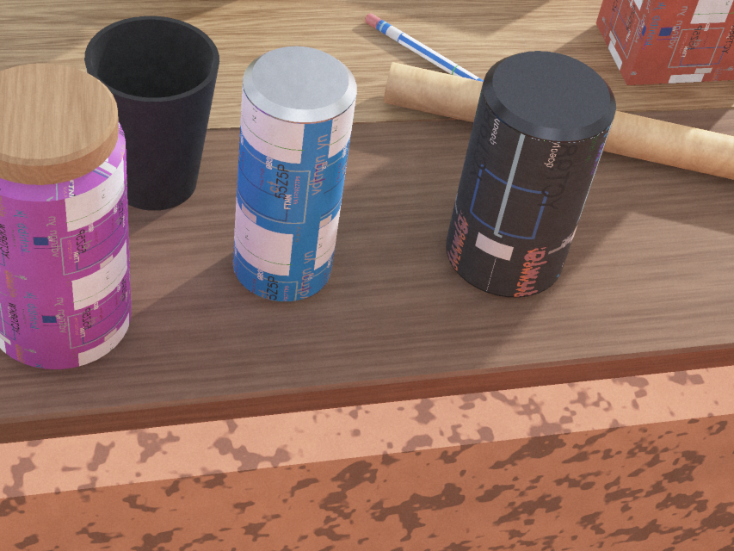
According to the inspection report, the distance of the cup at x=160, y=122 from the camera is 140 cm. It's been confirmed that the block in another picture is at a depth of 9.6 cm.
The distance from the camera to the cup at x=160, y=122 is 140 cm.
